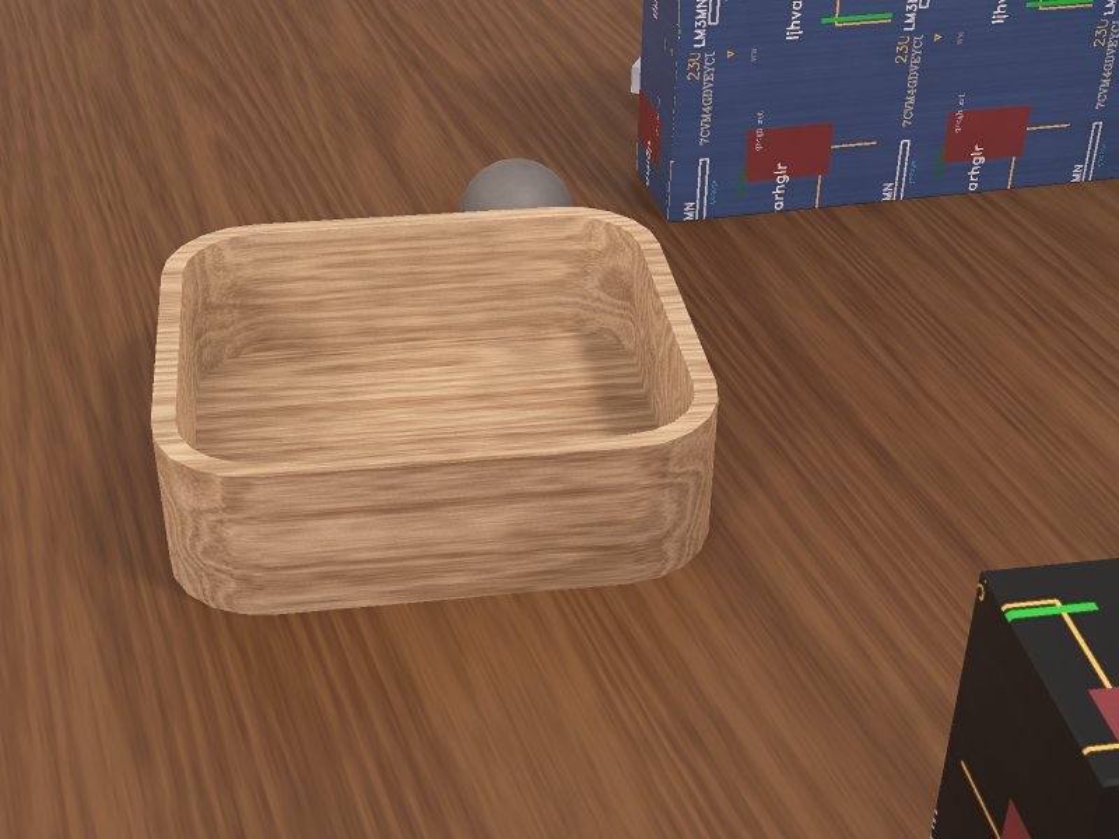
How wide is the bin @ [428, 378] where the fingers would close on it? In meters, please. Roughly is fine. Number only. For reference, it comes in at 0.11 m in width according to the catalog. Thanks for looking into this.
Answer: 0.11
